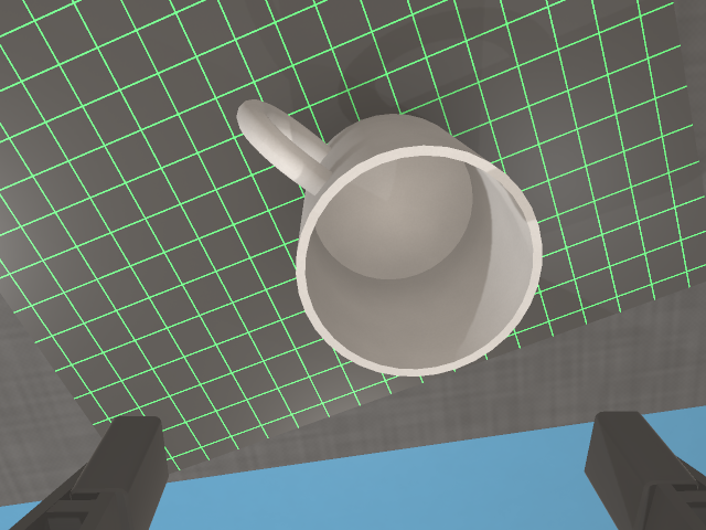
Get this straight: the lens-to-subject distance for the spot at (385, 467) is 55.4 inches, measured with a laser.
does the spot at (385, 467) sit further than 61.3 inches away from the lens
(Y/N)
N.
